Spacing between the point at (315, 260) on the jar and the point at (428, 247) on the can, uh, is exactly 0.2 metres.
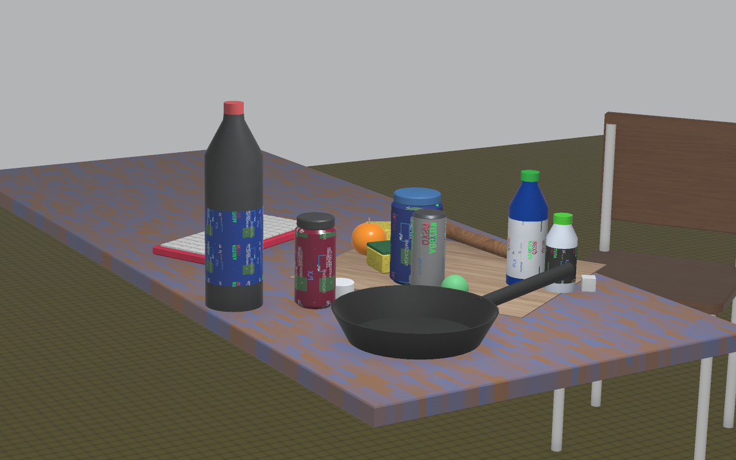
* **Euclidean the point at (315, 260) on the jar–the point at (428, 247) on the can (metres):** 0.2
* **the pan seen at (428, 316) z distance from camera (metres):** 2.6
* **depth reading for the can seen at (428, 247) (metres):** 2.7
